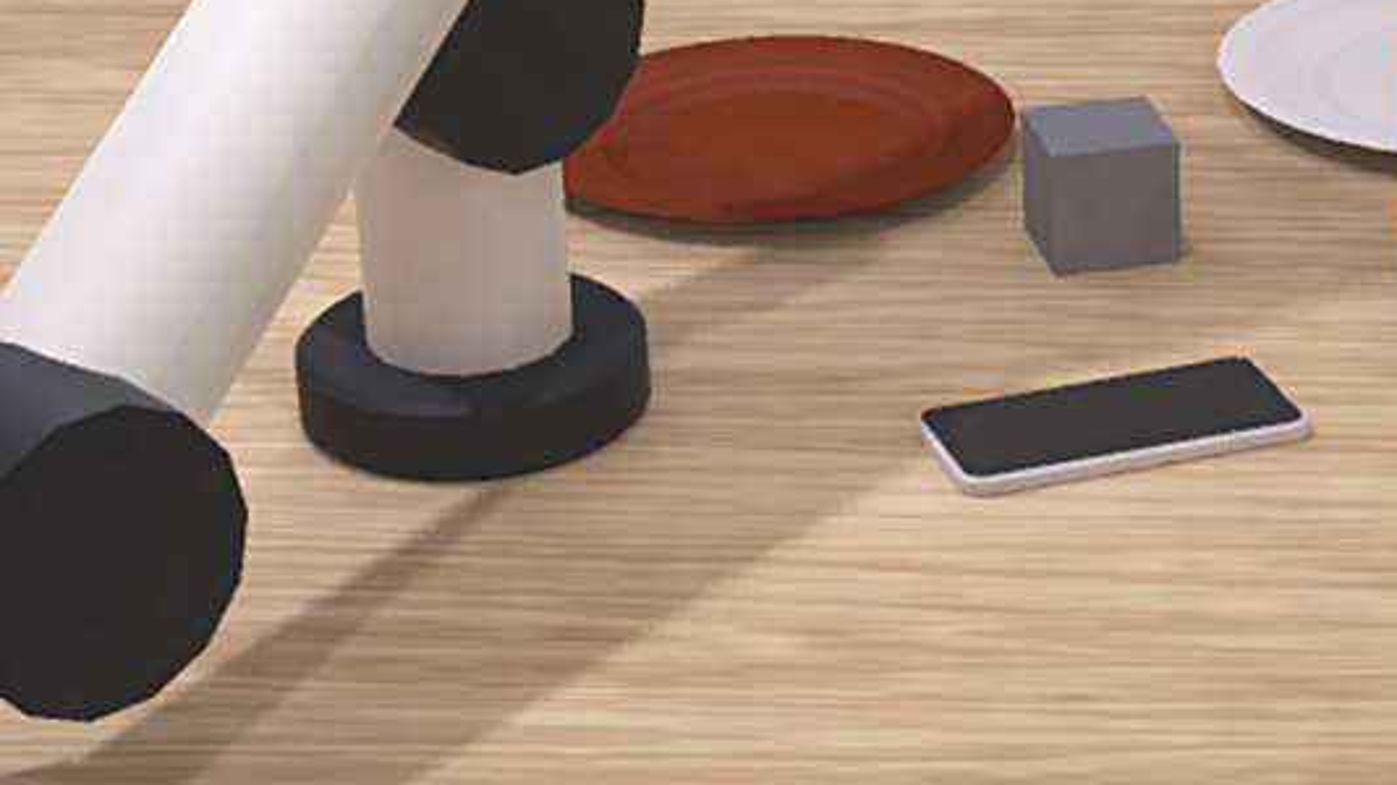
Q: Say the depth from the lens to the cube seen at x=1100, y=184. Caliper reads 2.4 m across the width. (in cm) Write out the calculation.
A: 2.4 m can't be right, so I'll go by the picture.
True size ~ 7.2 cm
Opposite edges: (1023, 194), (1179, 177)
Size in the image = sqrt((1179 - 1023)**2 + (194 - 177)**2) = 157 px
Focal length ~ 4530 px
Depth = focal length * true size / size in the image = 4530 * 7.2 / 157 = 207.7 cm
